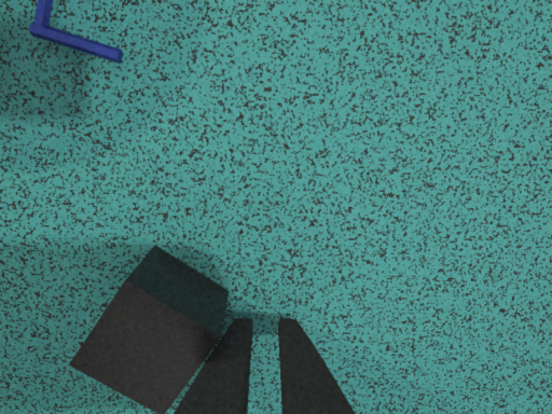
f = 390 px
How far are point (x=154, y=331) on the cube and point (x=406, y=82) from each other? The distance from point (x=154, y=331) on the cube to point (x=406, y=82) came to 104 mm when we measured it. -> 104 mm
